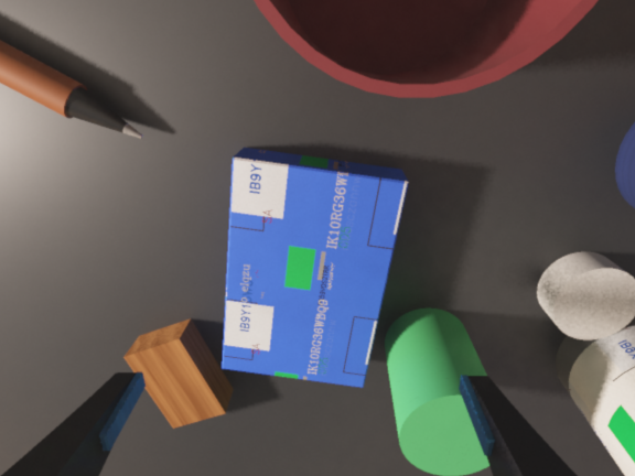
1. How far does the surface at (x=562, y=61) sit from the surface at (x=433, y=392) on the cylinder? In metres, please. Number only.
0.148
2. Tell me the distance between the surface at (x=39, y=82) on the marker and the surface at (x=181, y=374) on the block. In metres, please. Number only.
0.154
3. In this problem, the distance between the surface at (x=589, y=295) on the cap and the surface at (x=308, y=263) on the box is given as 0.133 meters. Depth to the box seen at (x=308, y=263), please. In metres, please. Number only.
0.192
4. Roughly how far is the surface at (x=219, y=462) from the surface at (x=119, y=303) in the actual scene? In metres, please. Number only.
0.129
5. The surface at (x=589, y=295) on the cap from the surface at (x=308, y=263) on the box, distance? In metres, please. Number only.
0.133
